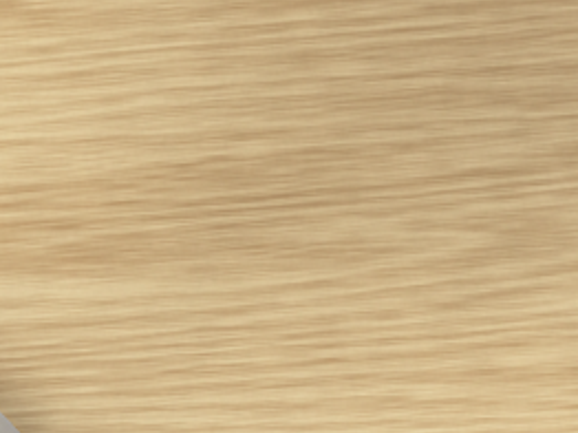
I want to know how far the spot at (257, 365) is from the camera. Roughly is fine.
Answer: around 20cm
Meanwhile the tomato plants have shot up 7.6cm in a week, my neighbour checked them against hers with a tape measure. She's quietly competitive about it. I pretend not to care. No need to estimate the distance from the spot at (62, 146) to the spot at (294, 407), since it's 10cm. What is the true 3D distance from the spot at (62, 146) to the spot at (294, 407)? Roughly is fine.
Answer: 10cm
